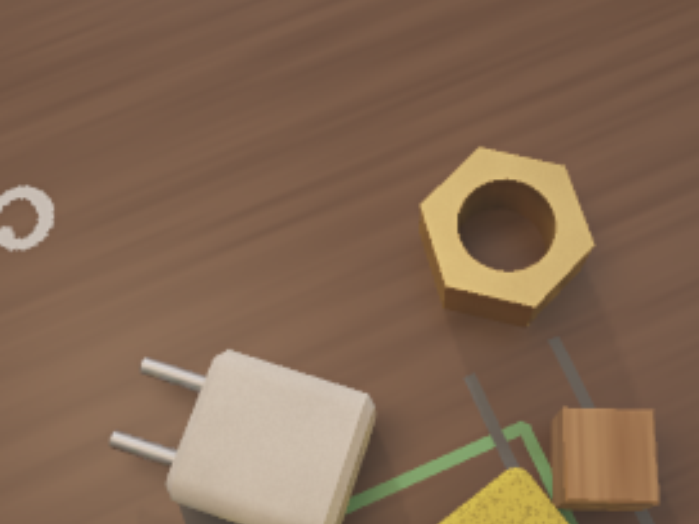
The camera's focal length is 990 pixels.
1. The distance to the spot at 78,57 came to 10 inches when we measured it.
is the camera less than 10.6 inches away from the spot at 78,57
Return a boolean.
True
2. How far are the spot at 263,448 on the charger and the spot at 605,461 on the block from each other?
I get 2.7 inches.
